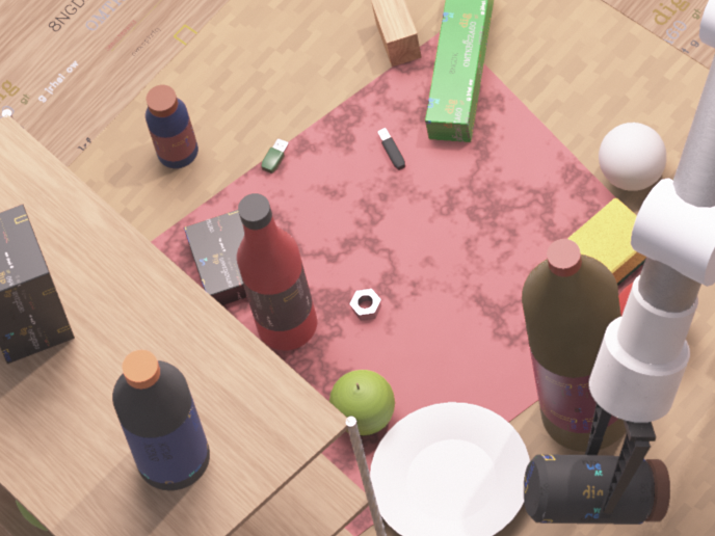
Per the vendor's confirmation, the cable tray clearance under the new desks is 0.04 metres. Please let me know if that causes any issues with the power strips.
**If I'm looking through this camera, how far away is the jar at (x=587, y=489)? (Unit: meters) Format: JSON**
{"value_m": 3.44}

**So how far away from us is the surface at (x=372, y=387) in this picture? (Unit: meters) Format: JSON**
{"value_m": 3.67}

